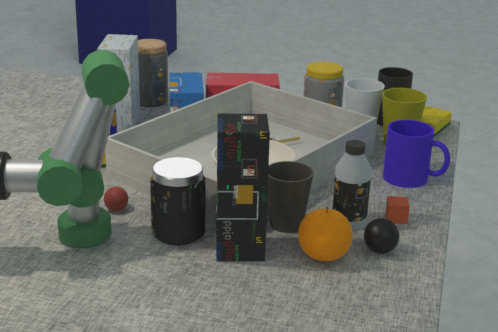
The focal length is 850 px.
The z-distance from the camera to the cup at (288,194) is 1.28 m.
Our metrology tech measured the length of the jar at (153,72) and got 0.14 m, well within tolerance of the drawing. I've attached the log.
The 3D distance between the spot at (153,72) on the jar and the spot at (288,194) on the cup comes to 0.58 m.
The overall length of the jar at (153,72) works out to 0.14 m.
